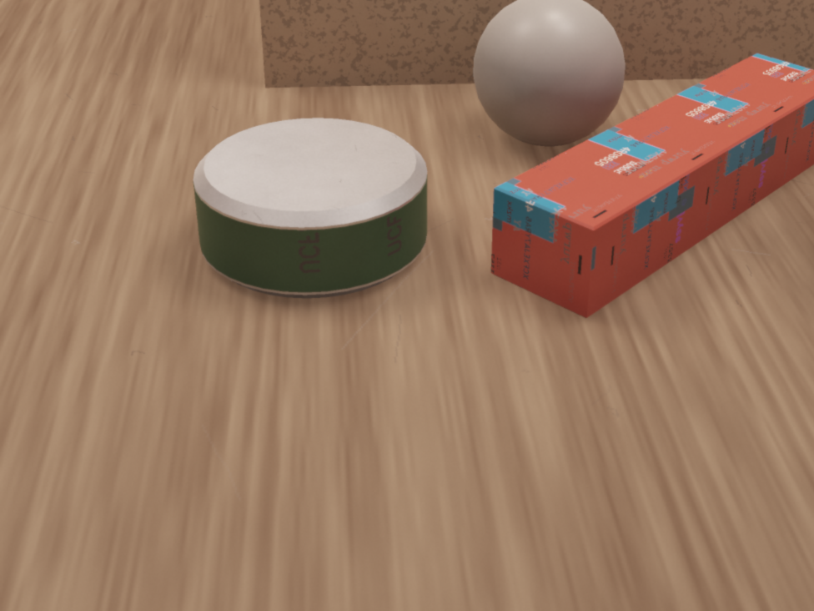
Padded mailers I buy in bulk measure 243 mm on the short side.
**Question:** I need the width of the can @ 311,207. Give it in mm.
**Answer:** 82 mm

